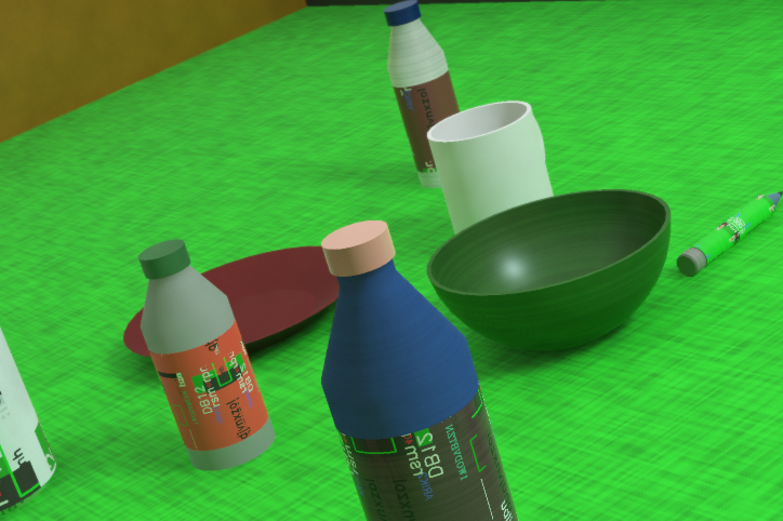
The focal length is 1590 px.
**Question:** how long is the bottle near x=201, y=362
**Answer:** about 149 mm

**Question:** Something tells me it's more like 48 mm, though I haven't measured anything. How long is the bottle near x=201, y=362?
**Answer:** about 149 mm

